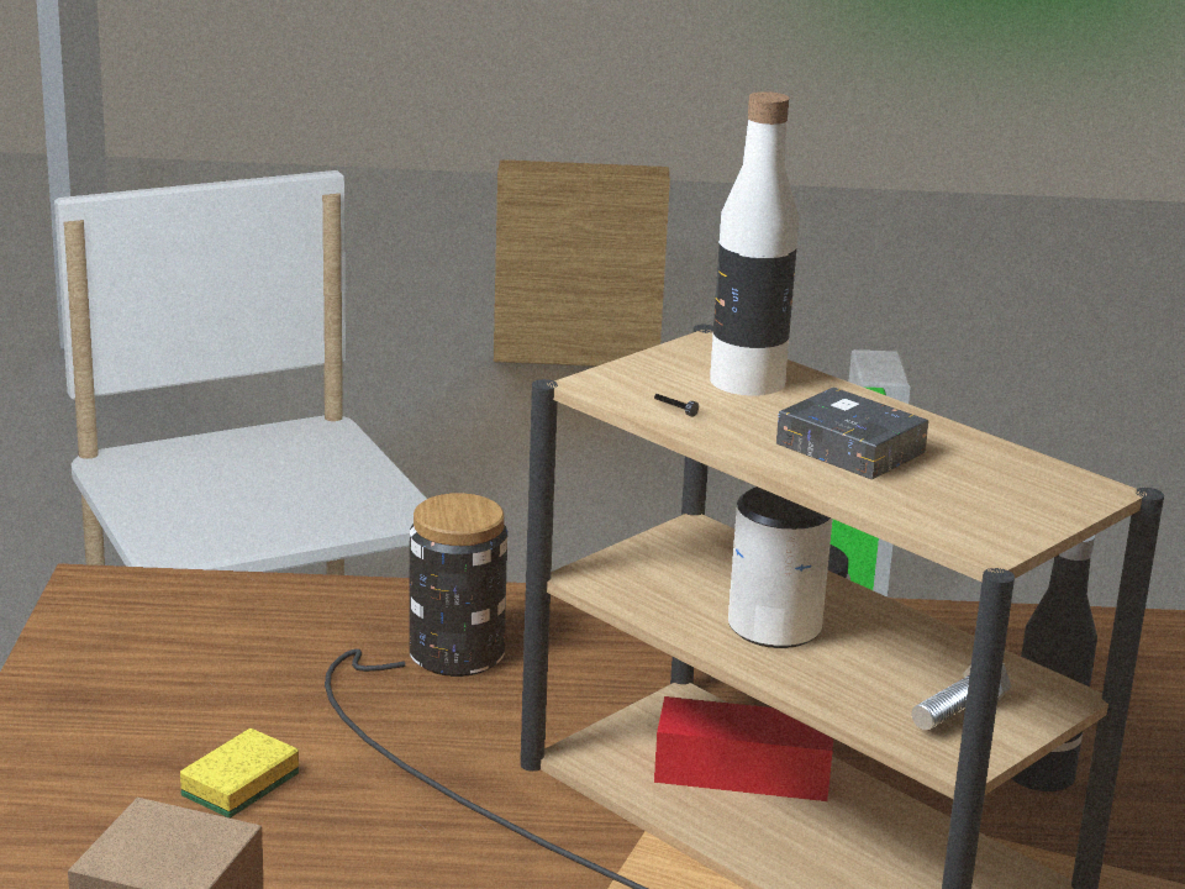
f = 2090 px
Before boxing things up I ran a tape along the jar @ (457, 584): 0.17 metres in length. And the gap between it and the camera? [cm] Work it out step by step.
Actual size = 17.0 cm (your figure)
Edges: (456, 676), (459, 494)
Size in pixels = √((459 − 456)² + (676 − 494)²) = 182 px
Distance from the camera = focal length × actual size / size in pixels = 2090 × 17.0 / 182 = 195.2 cm
